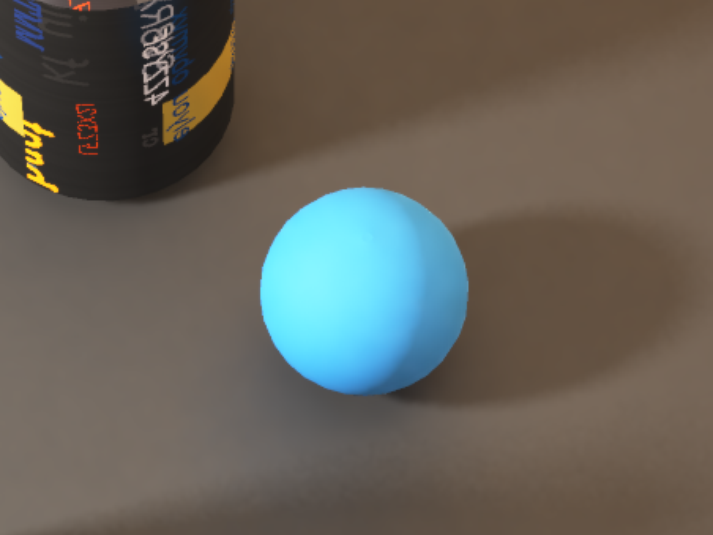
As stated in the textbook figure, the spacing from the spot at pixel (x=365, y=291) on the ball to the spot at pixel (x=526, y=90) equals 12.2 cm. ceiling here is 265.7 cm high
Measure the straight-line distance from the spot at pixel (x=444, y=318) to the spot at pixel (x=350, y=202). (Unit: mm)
40 mm
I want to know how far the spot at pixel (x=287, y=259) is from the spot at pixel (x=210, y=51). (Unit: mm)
64 mm
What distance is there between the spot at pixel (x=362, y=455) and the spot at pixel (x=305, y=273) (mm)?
60 mm
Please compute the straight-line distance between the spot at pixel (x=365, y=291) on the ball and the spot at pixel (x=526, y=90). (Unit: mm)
122 mm
